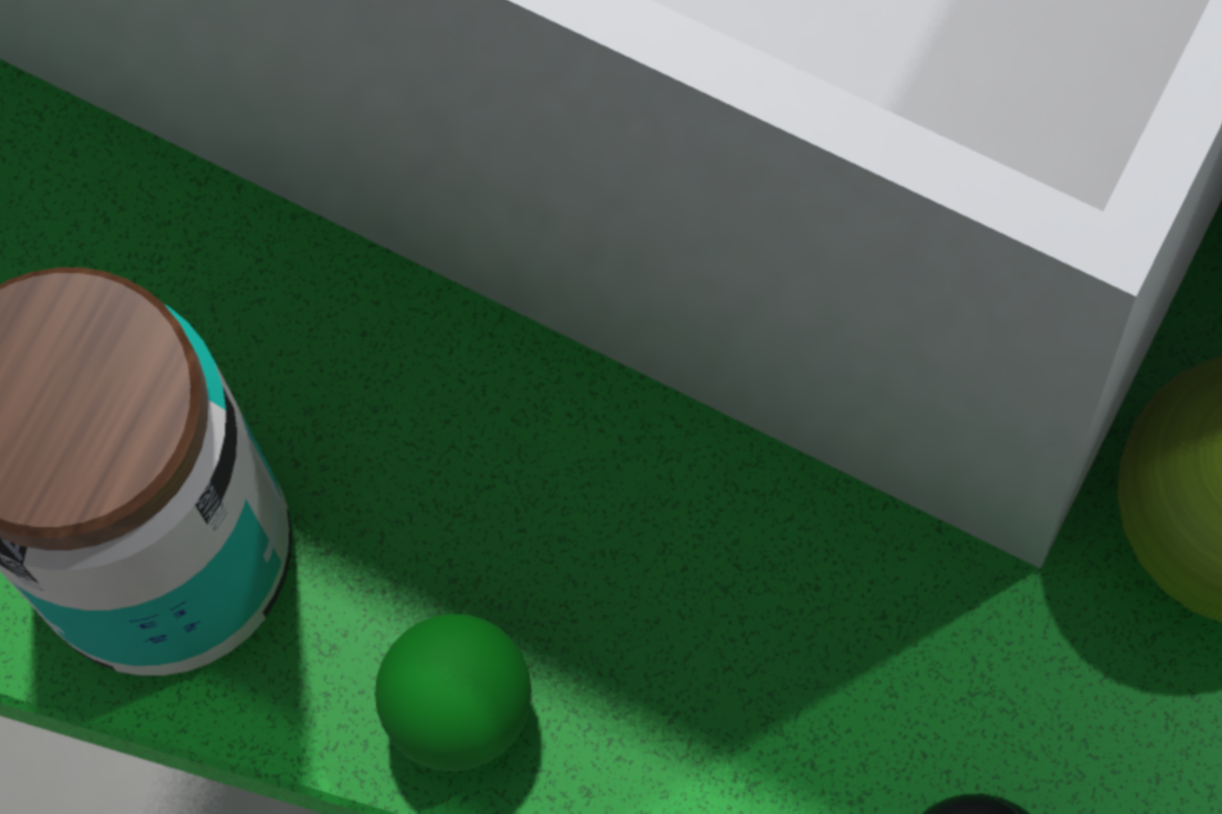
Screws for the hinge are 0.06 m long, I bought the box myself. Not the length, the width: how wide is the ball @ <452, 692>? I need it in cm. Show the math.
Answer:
Distance from the camera ≈ 78.6 cm
Edge pixels: (375, 692), (530, 692)
Size in pixels = 530 - 375 = 155 px
Focal length ≈ 3120 px
Actual size = distance from the camera · size in pixels / focal length = 78.6 · 155 / 3120 = 3.9 cm
